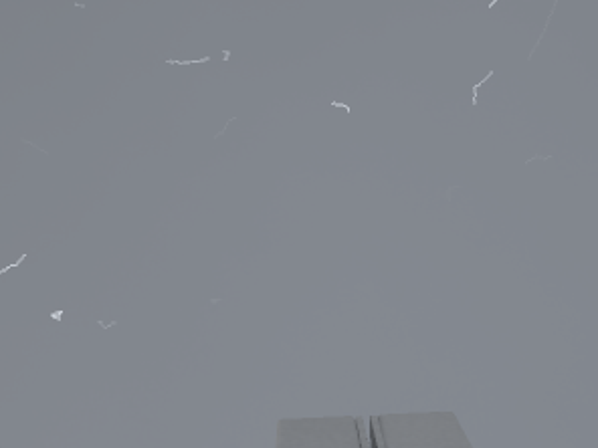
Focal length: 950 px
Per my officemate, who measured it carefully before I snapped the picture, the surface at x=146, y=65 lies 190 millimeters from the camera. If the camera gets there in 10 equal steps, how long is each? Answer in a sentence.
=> It works out to 19 millimeters.
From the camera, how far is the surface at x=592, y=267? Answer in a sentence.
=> The surface at x=592, y=267 sits 168 millimeters from the camera.
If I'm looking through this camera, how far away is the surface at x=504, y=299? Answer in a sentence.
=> The distance between the lens and the surface at x=504, y=299 is 168 millimeters.
